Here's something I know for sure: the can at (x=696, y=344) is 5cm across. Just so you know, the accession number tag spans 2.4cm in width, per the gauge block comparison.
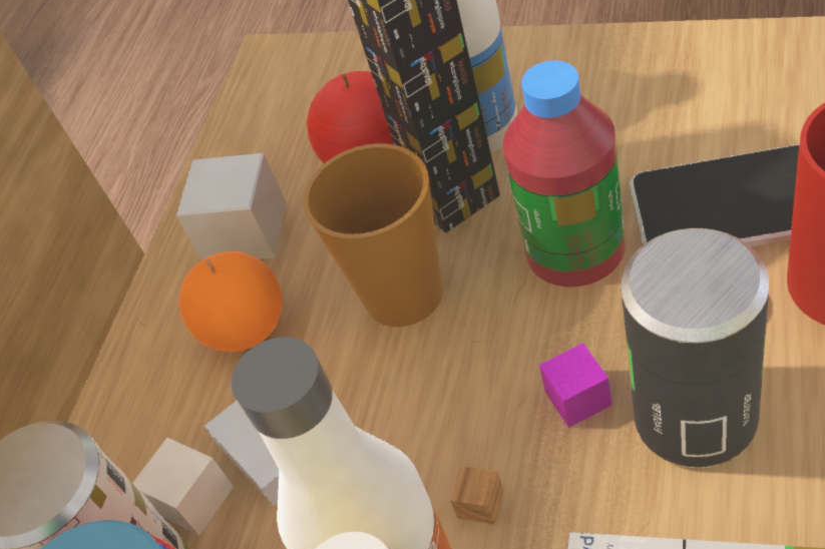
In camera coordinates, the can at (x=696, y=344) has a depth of 37cm.
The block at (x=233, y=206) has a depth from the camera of 54cm.
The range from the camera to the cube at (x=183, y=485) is 46cm.
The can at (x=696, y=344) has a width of 5cm.
